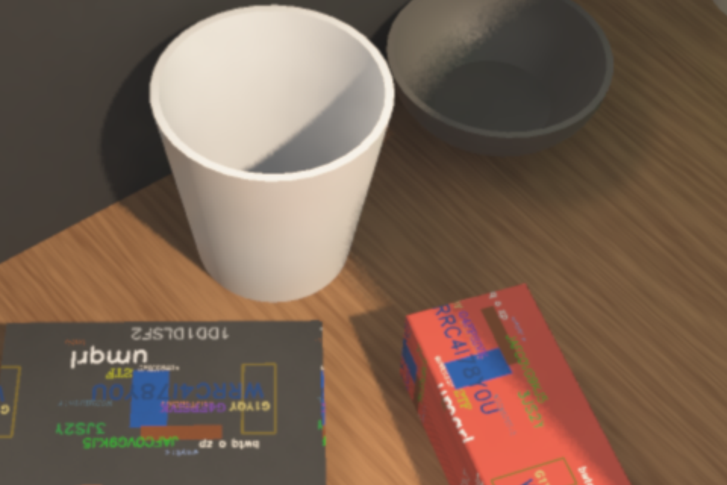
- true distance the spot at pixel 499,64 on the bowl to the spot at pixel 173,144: 20 centimetres
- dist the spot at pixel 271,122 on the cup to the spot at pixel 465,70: 11 centimetres
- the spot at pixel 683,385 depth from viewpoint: 59 centimetres
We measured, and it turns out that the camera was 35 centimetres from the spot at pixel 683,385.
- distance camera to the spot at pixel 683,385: 35 centimetres
